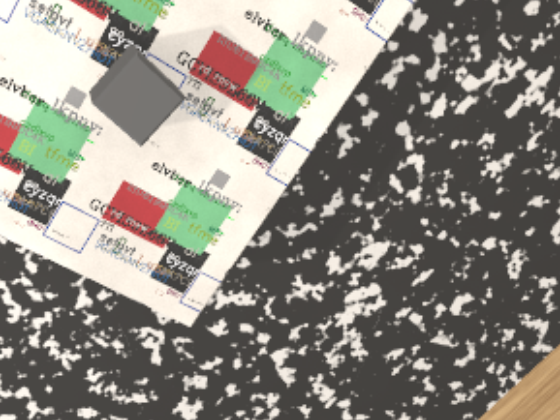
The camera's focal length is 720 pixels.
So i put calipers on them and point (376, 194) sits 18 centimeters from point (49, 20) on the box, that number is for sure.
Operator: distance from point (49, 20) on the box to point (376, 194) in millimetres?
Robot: 180 millimetres
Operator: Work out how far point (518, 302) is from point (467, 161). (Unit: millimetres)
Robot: 90 millimetres
